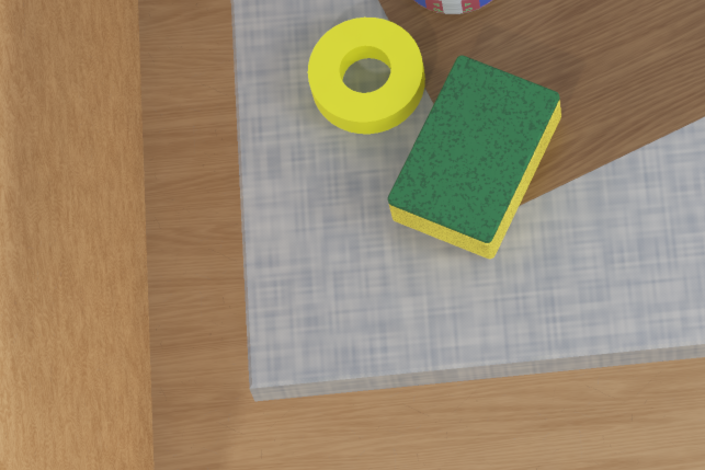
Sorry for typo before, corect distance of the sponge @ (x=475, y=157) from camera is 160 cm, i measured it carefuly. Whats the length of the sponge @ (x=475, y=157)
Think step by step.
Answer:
Depth ≈ 160.0 cm, as given
Endpoints: (436, 237), (513, 75)
Apparent size = √((513 − 436)² + (237 − 75)²) = 179 px
Focal length ≈ 3030 px
Physical size = depth × apparent size / focal length = 160.0 × 179 / 3030 = 9.5 cm
